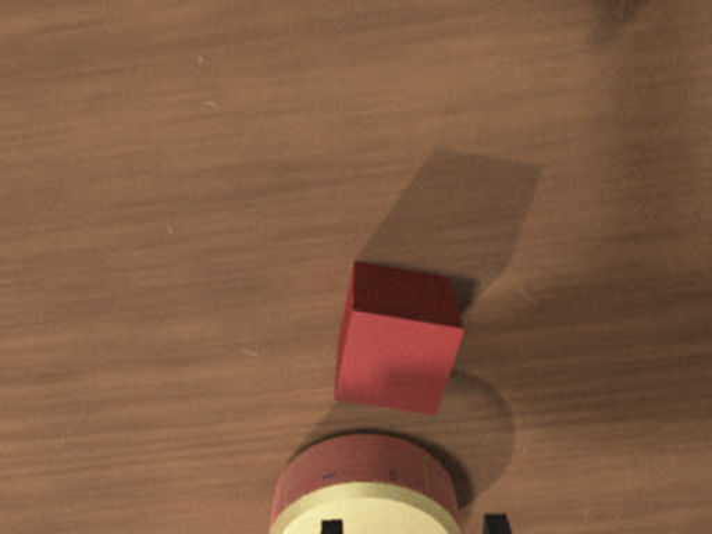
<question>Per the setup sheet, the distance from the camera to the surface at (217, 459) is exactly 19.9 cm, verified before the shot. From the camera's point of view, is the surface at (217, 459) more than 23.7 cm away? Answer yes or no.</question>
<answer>no</answer>
